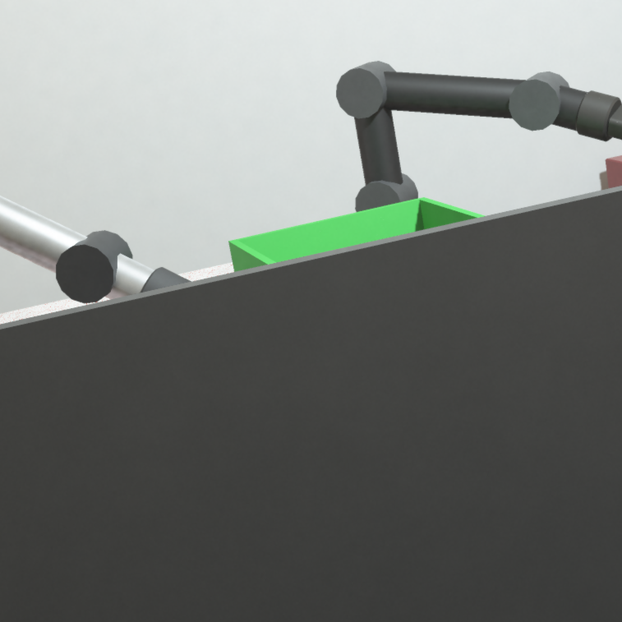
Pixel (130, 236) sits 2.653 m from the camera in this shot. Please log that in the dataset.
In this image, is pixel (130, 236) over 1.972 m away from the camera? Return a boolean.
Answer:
true
